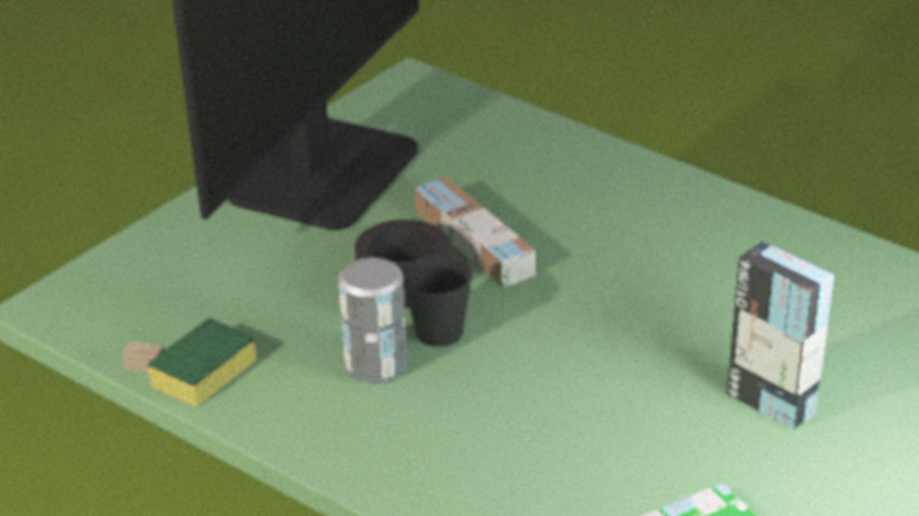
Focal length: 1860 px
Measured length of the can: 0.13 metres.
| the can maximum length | 0.13 metres |
